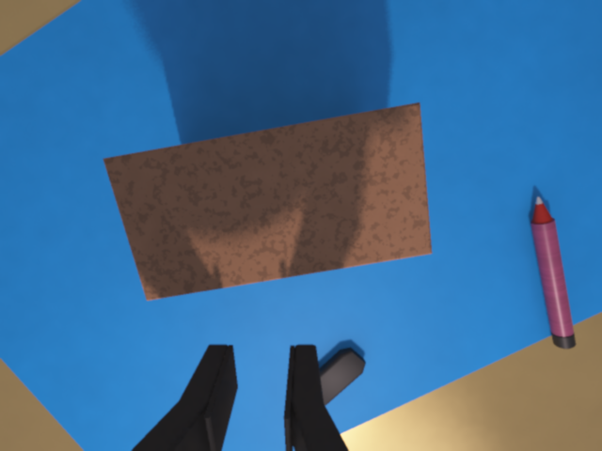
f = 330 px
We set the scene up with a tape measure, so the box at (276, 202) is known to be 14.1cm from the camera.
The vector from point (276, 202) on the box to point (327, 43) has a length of 13.8cm.
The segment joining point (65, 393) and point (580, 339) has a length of 43.7cm.
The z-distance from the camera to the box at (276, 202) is 14.1cm.
